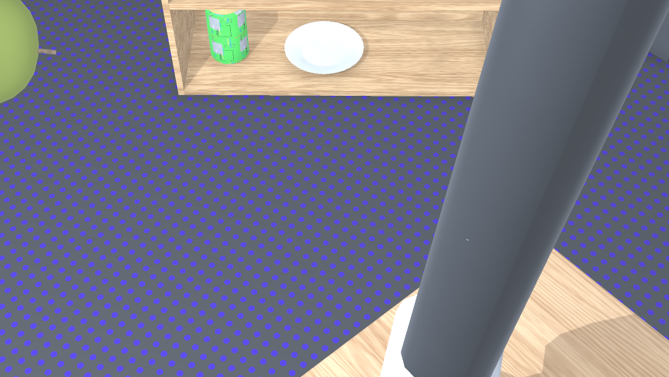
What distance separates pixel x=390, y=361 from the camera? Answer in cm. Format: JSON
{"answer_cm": 61.4}
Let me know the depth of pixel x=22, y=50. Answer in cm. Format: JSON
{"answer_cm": 46.3}
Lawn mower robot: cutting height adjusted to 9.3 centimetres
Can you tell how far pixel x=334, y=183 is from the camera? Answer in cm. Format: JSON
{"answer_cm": 168.9}
